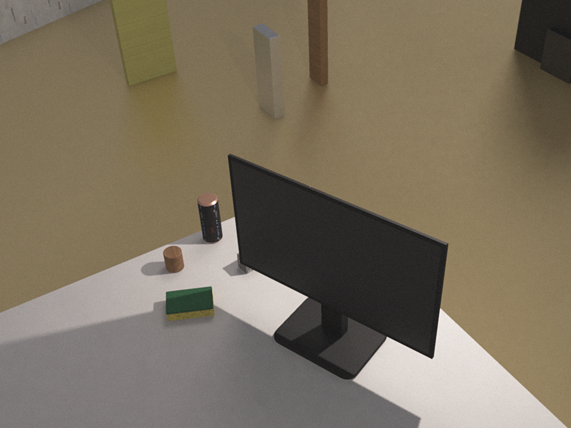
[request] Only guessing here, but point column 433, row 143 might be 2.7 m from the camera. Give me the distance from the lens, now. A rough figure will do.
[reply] 3.7 m
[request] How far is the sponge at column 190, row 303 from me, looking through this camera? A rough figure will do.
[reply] 1.8 m
